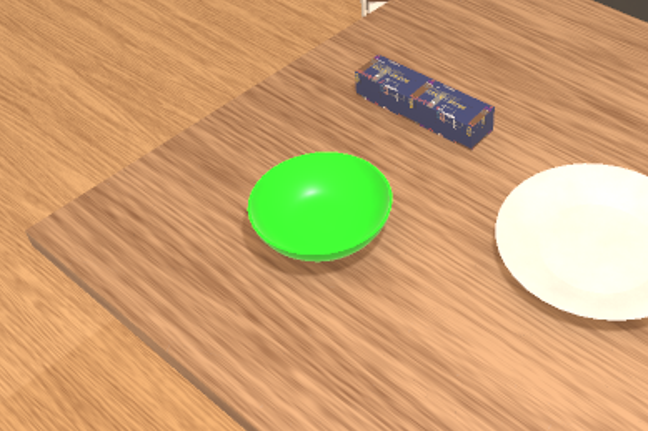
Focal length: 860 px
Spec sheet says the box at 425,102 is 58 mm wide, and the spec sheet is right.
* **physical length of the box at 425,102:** 189 mm
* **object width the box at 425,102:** 58 mm
